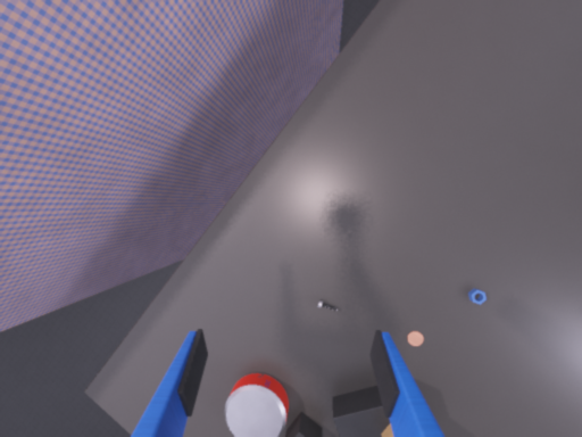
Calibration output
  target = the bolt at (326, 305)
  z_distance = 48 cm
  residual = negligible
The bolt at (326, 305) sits 48 cm from the camera.
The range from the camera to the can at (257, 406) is 47 cm.
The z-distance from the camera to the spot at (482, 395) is 47 cm.
